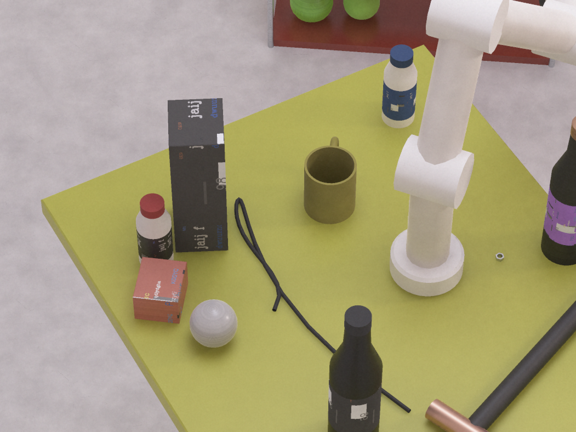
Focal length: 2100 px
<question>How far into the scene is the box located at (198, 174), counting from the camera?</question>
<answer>8.3 feet</answer>
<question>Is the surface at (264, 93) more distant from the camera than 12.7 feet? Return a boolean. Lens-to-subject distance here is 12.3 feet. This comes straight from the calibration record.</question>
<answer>False</answer>
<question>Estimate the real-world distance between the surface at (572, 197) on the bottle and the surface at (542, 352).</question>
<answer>0.6 feet</answer>
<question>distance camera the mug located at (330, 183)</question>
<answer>8.2 feet</answer>
